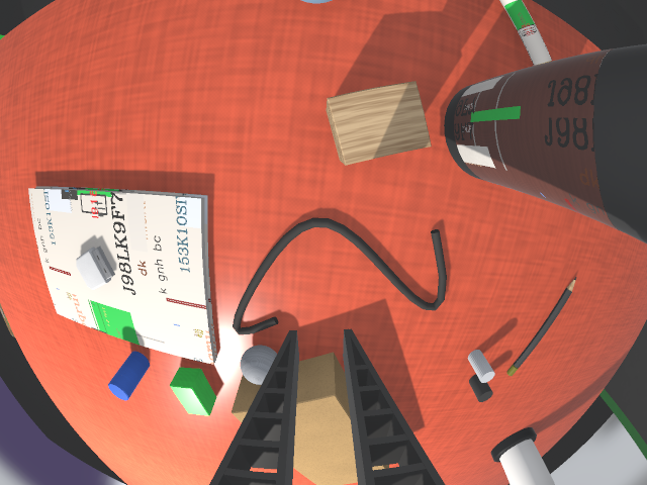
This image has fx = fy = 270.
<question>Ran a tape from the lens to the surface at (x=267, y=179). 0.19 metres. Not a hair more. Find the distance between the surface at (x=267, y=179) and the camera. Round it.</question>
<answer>0.19 metres, going by the figure you gave.</answer>
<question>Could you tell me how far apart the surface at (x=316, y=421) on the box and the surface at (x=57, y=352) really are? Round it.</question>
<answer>Straight line: 0.44 metres.</answer>
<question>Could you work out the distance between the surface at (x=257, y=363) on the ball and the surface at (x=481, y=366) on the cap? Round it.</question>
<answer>0.22 metres</answer>
